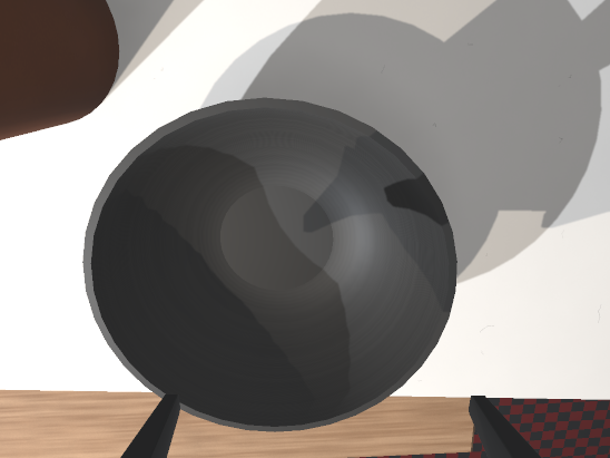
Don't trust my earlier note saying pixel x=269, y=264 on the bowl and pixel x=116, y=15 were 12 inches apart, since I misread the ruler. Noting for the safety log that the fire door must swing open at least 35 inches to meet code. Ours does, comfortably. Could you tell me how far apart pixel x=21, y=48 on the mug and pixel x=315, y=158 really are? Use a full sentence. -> Pixel x=21, y=48 on the mug and pixel x=315, y=158 are 4.3 inches apart.
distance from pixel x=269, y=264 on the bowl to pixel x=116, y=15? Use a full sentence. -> A straight line from pixel x=269, y=264 on the bowl to pixel x=116, y=15 would be 5 inches long.
